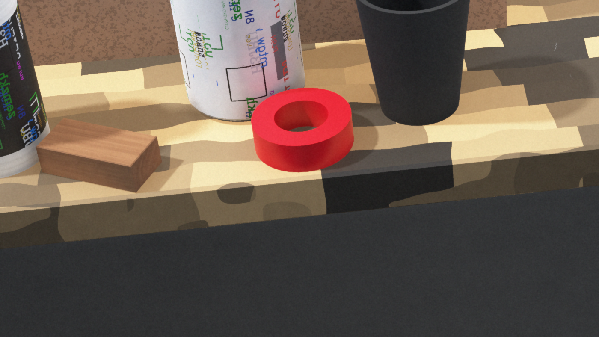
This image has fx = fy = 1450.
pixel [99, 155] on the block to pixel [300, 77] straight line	13.6 centimetres.
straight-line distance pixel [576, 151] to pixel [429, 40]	10.6 centimetres.
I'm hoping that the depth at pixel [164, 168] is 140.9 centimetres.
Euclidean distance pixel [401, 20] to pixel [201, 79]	13.4 centimetres.
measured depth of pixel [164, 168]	84.8 centimetres.
